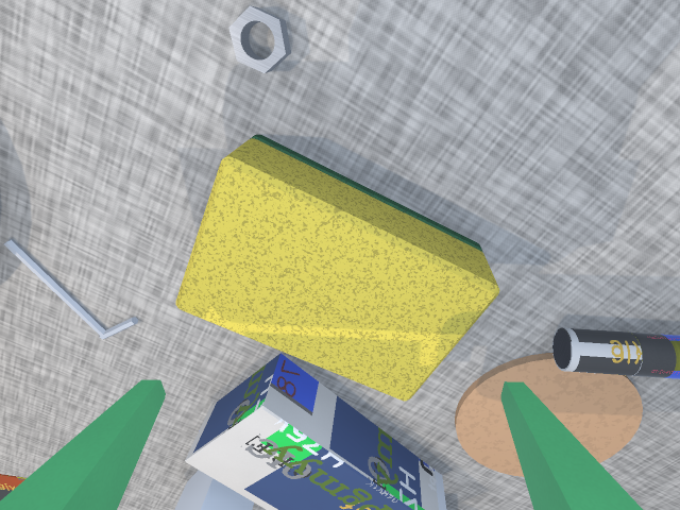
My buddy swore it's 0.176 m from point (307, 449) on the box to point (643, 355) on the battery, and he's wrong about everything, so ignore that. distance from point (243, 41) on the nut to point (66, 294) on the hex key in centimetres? 14.5
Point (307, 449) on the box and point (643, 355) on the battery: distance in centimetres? 14.8
